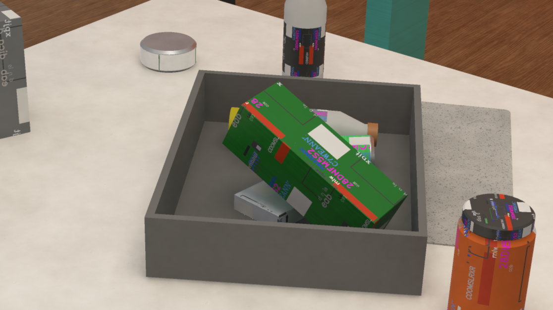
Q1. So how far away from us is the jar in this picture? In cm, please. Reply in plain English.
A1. Seen from the camera, the jar lies at a depth of 118 cm.

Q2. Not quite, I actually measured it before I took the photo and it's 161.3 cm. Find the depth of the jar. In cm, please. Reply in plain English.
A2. Measured from the camera, the jar is 161.3 cm away.

